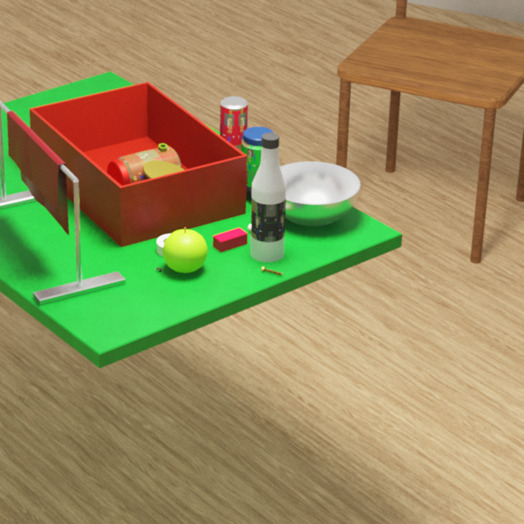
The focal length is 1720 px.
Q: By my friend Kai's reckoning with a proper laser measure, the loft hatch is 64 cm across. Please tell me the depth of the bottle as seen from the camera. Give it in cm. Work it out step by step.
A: Real span ~ 5.9 cm
Edges: (251, 197), (285, 198)
Span in the image = sqrt((285 - 251)**2 + (198 - 197)**2) = 34 px
Depth = focal length * real span / span in the image = 1720 * 5.9 / 34 = 298.5 cm
